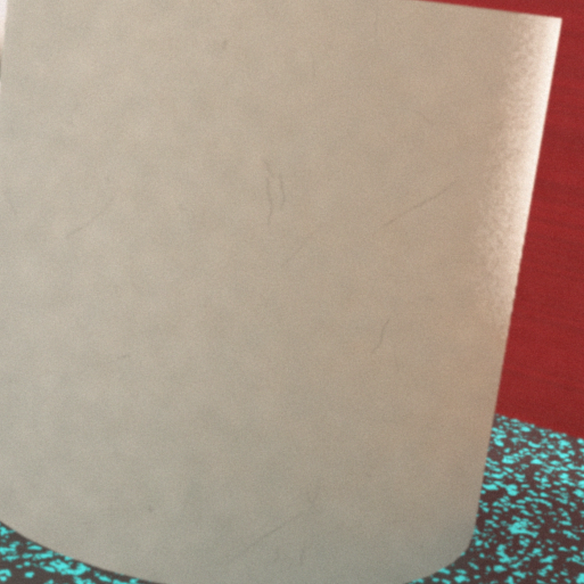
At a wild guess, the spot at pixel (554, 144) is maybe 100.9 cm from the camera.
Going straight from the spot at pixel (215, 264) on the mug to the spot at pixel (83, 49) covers 3.6 cm.
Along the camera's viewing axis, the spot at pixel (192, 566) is 20 cm out.
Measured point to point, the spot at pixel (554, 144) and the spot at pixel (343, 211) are 41 cm apart.
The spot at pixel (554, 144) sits 58.3 cm from the camera.
